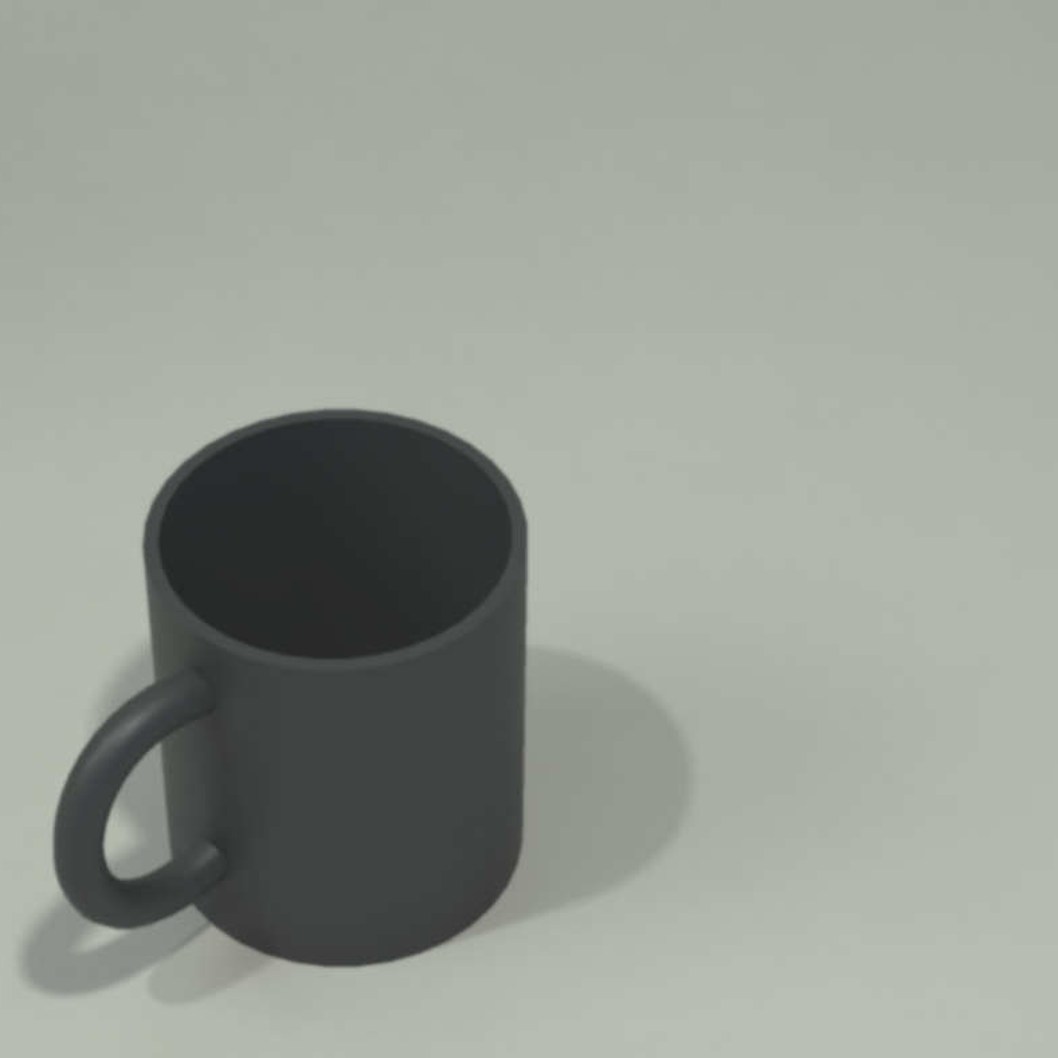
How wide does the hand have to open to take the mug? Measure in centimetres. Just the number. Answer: 7.6
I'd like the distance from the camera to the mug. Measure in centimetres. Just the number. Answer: 63.9
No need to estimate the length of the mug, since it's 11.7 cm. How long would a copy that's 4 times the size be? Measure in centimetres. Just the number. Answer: 46.8
